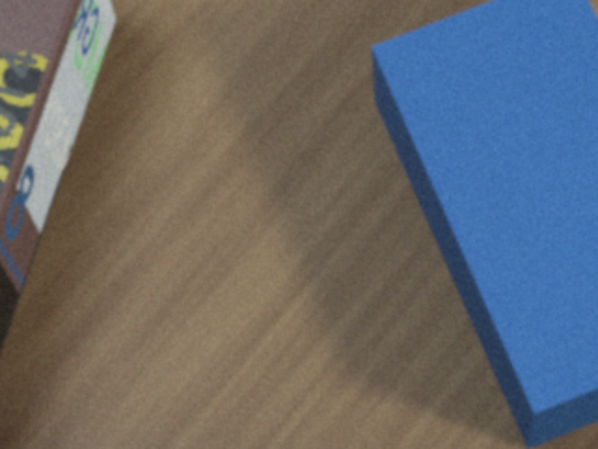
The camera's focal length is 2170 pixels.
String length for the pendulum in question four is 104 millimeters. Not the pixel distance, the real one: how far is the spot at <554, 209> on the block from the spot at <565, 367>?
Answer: They're about 26 millimeters apart.
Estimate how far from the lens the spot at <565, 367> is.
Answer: 338 millimeters.
